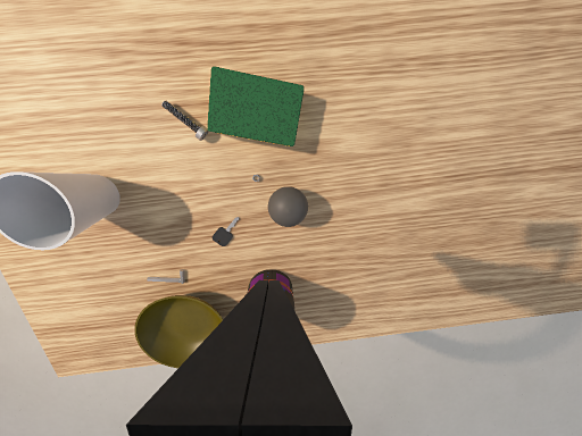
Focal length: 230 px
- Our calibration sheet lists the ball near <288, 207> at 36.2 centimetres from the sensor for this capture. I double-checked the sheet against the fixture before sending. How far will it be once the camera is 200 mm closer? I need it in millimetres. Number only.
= 162
